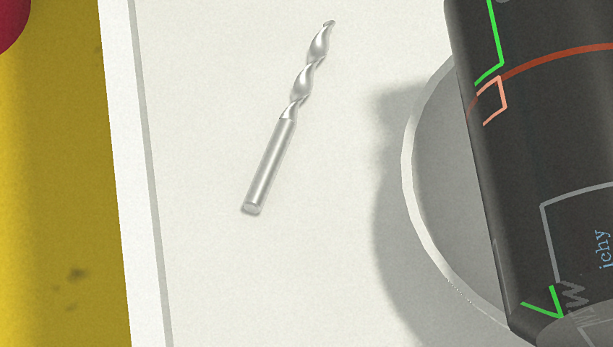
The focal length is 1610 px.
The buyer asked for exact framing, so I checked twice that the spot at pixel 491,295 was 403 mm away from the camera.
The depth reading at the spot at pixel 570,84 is 350 mm.
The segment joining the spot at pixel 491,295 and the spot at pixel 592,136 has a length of 71 mm.
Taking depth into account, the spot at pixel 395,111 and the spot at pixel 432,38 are 27 mm apart.
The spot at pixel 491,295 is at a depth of 403 mm.
